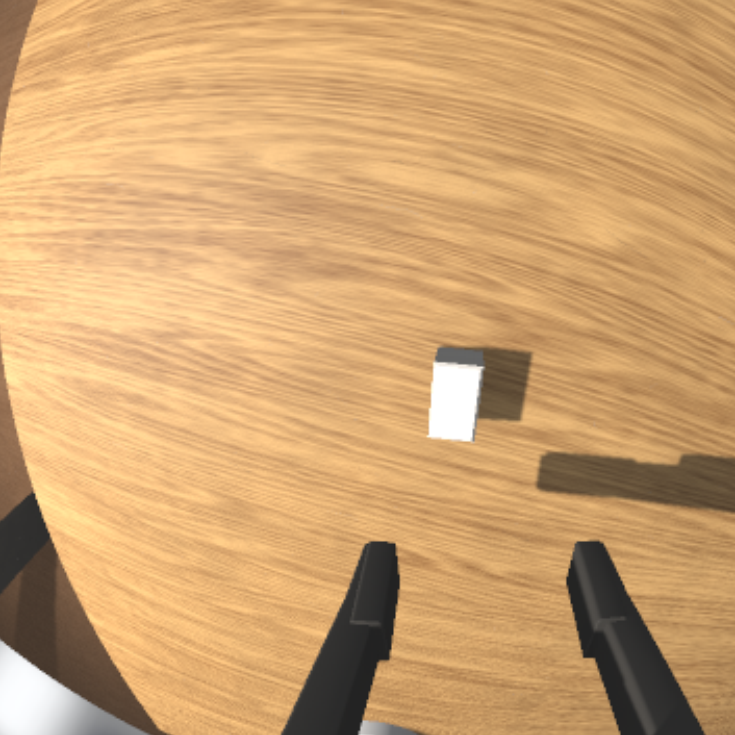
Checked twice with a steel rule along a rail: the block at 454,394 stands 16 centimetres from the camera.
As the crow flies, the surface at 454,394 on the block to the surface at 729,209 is 15 centimetres.
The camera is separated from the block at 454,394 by 16 centimetres.
